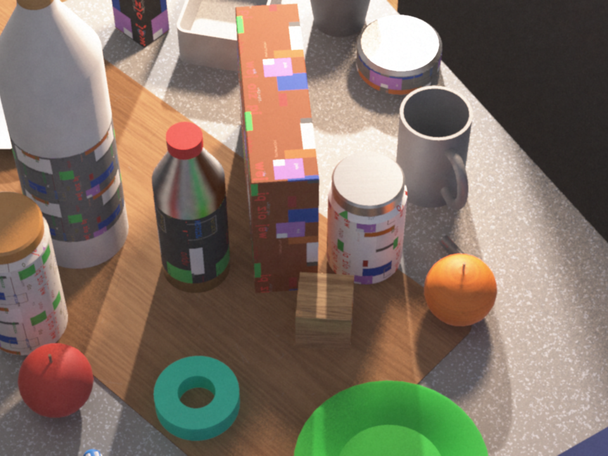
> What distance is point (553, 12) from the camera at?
1570 millimetres
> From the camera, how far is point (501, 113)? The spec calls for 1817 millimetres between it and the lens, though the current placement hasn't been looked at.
1767 millimetres
